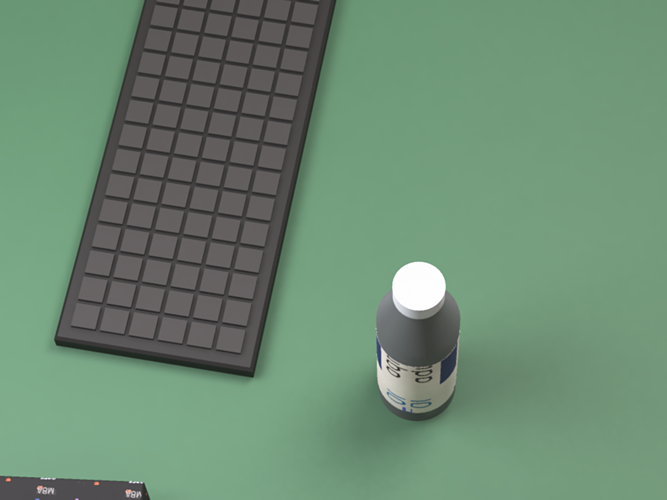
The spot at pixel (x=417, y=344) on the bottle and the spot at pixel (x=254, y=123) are 25 centimeters apart.
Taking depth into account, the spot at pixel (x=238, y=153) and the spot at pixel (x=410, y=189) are 11.7 centimeters apart.
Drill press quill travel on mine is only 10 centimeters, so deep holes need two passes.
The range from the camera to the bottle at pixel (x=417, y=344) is 116.5 centimeters.
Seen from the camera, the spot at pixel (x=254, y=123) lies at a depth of 134.6 centimeters.
